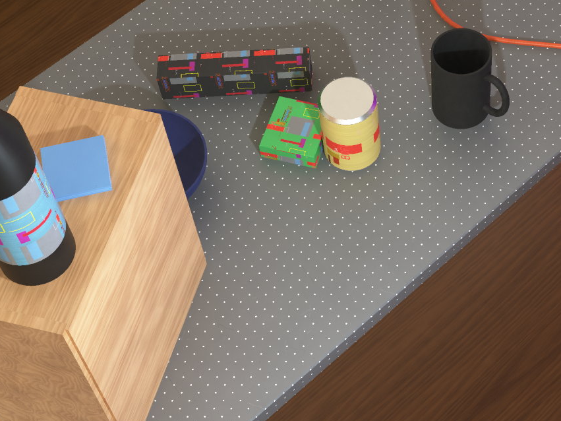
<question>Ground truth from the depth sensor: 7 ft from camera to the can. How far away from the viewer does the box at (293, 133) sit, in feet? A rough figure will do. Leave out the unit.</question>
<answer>7</answer>
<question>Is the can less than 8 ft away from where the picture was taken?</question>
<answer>yep</answer>
